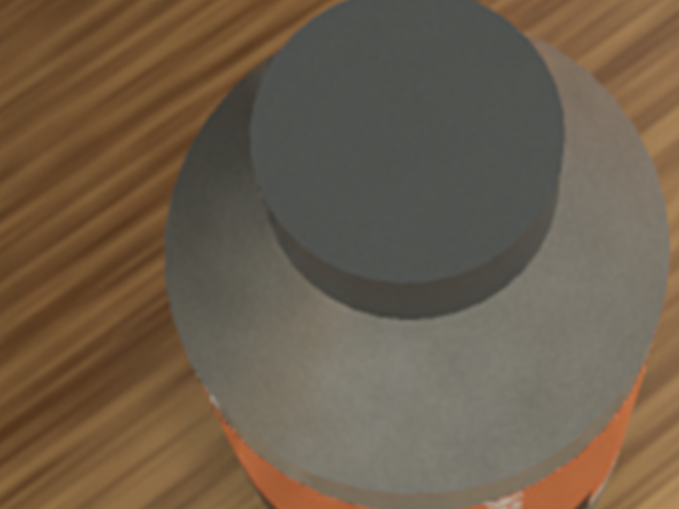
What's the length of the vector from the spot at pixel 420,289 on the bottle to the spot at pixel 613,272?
0.03 m

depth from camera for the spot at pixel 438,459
0.22 m

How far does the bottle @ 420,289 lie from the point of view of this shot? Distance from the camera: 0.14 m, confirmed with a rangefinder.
0.14 m

